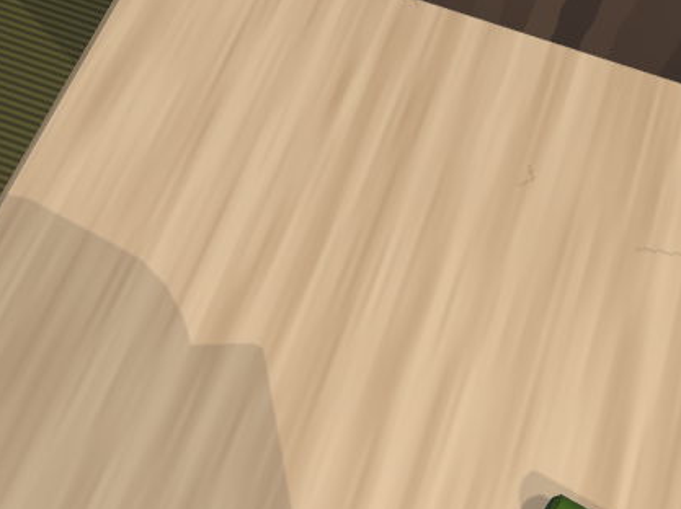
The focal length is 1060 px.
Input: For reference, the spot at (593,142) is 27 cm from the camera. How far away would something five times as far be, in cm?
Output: 135 cm.
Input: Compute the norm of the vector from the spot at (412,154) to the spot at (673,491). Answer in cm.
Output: 9.8 cm.
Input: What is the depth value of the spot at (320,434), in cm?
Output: 23 cm.
